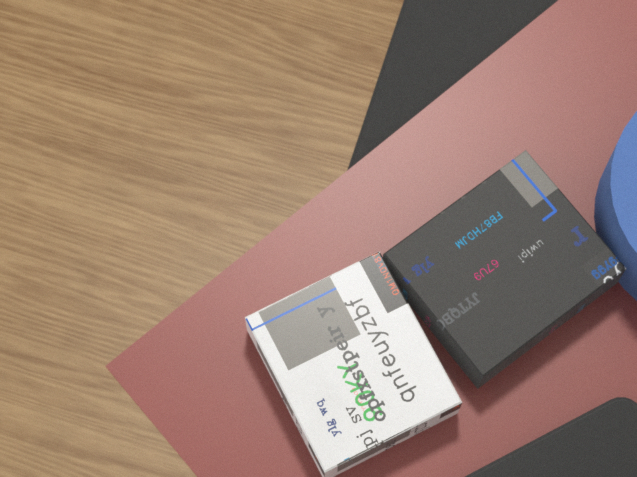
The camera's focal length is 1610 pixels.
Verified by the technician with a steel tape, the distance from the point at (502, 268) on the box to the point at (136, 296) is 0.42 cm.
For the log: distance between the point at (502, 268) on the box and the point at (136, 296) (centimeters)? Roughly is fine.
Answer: About 94 cm, going by the photo. Is 0.42 cm a typo?
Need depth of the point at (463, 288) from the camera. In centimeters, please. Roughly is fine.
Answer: 75 cm
